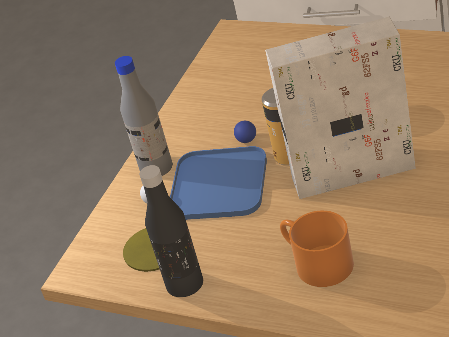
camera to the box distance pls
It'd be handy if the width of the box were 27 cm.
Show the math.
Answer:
Actual size ≈ 20.0 cm
Endpoints: (280, 121), (406, 94)
Apparent size = sqrt((406 - 280)^2 + (121 - 94)^2) = 129 px
Focal length ≈ 1120 px
Distance = focal length * actual size / apparent size = 1120 * 20.0 / 129 = 173.6 cm
